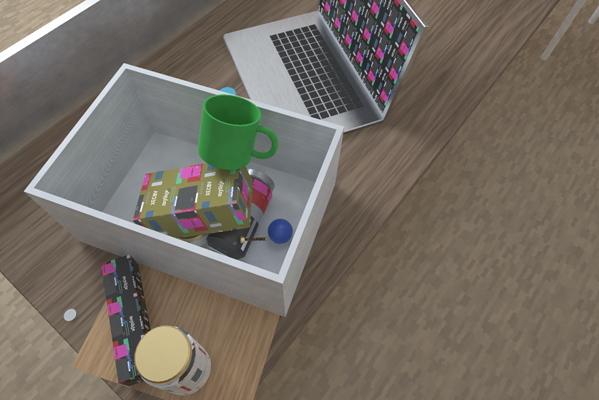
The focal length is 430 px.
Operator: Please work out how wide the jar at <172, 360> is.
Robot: 72 mm
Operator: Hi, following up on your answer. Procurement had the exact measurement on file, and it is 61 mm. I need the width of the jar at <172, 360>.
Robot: 61 mm
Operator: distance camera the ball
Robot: 588 mm
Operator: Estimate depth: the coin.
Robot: 564 mm
